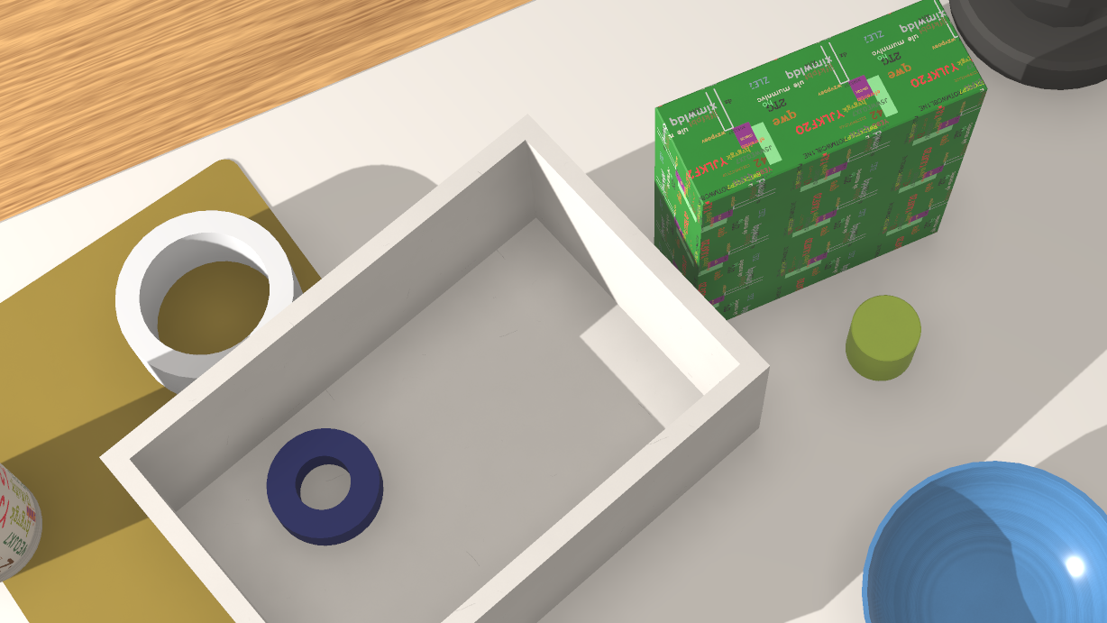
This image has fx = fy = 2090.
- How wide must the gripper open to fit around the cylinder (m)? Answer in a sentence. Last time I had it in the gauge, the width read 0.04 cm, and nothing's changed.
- About 0.04 m, going by the photo. Is 0.04 cm a typo?
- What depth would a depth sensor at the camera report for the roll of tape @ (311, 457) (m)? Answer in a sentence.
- Its depth is about 1.211 m.
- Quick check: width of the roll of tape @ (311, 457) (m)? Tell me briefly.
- Around 0.064 m across.
